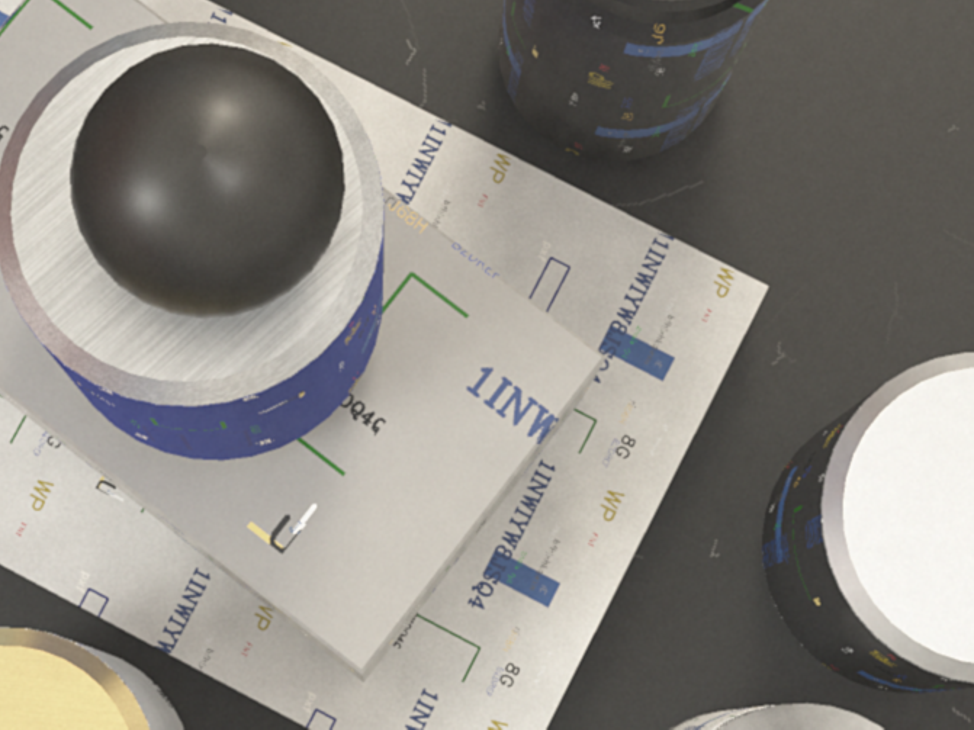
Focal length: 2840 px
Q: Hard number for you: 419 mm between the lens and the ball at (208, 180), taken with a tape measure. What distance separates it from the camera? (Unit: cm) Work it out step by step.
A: Distance = 41.9 cm, as given
No estimate is needed, so the answer is 41.9 cm.
